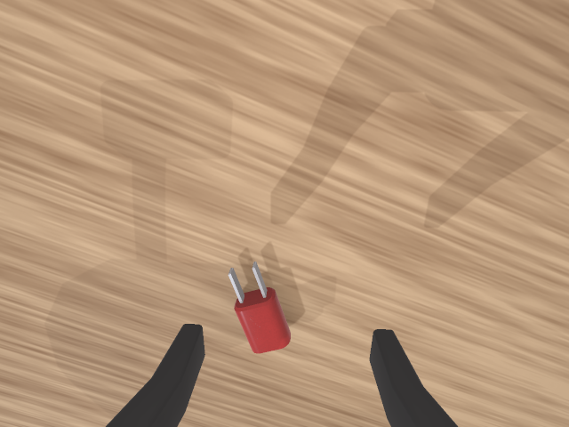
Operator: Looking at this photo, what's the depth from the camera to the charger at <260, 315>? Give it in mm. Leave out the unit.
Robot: 155
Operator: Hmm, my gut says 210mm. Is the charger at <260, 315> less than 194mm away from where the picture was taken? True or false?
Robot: true
